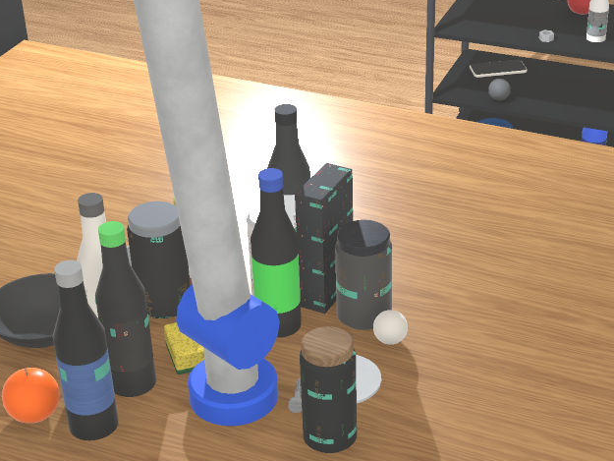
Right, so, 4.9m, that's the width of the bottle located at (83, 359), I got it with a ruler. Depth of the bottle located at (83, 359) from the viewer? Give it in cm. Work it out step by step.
4.9m can't be right, so I'll go by the picture.
Real span ~ 5.8 cm
Edge pixels: (56, 354), (106, 346)
Span in the image = sqrt((106 - 56)**2 + (354 - 346)**2) = 51 px
Focal length ~ 1330 px
Distance from the camera = focal length * real span / span in the image = 1330 * 5.8 / 51 = 151.3 cm
